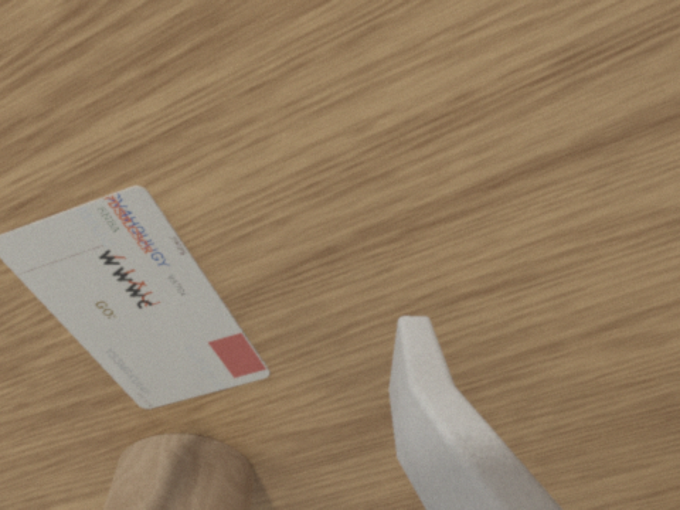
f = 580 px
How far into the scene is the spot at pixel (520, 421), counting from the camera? 22.9 centimeters
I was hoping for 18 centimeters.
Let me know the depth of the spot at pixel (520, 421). 22.9 centimeters
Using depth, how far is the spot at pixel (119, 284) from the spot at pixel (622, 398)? 18.6 centimeters
